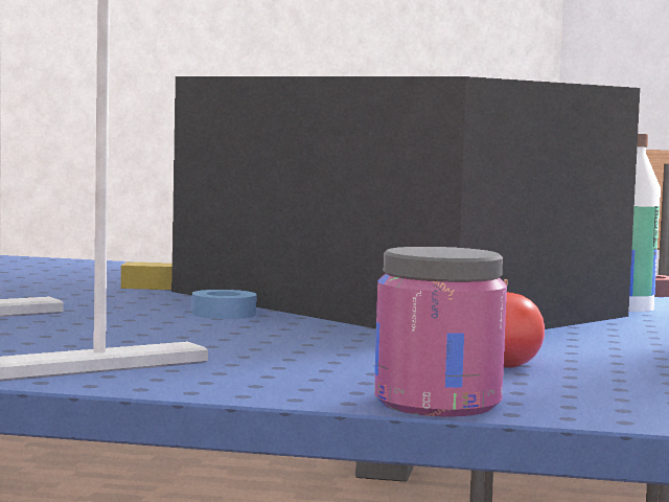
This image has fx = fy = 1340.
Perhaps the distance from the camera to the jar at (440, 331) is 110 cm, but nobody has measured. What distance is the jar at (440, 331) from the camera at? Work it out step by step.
Physical size ≈ 8.1 cm
Endpoints: (377, 329), (504, 333)
Size in the image = sqrt((504 - 377)^2 + (333 - 329)^2) = 127 px
Depth = focal length * physical size / size in the image = 1340 * 8.1 / 127 = 85.5 cm
